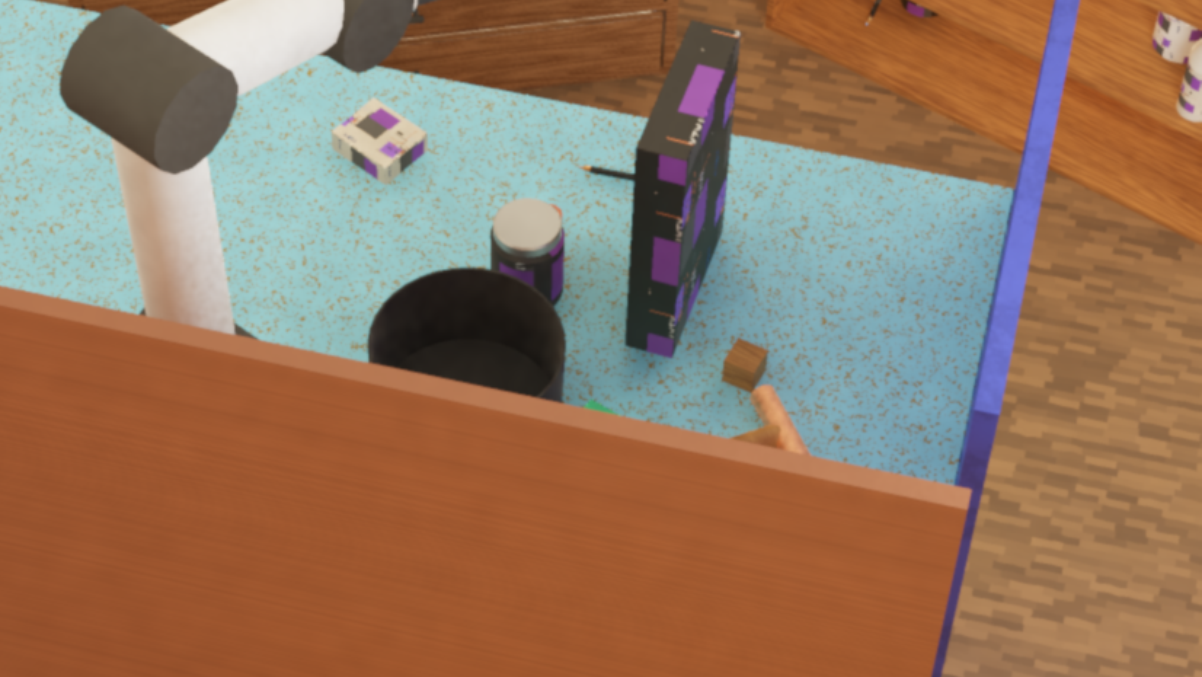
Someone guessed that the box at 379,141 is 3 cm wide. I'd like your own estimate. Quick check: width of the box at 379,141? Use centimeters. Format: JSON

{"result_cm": 9}

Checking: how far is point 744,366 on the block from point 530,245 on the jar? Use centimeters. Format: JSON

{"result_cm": 25}

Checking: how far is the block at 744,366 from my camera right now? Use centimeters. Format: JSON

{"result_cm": 300}

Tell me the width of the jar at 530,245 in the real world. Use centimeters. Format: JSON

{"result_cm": 8}

